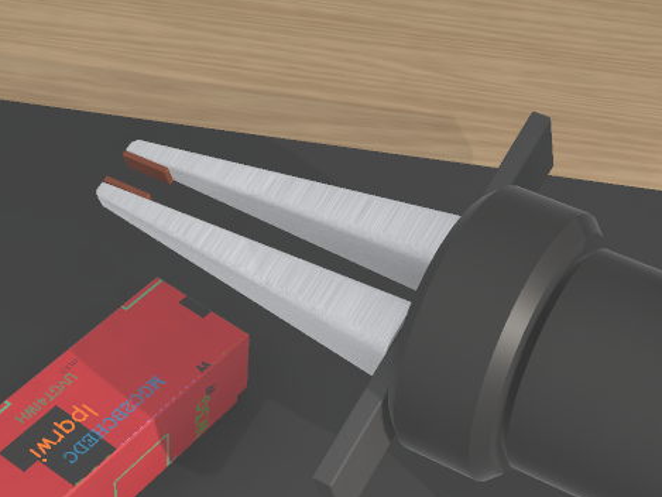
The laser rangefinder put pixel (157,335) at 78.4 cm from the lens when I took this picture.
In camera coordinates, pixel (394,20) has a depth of 280.1 cm.
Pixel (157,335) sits 78.4 cm from the camera.
